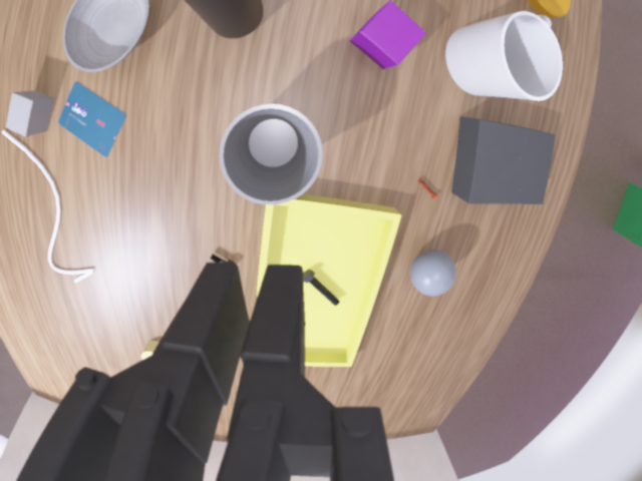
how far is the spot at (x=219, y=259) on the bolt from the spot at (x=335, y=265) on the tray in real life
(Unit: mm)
135 mm.

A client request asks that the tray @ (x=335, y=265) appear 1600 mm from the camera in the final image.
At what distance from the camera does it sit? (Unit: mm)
351 mm.

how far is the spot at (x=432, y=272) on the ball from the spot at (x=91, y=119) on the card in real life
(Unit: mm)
415 mm.

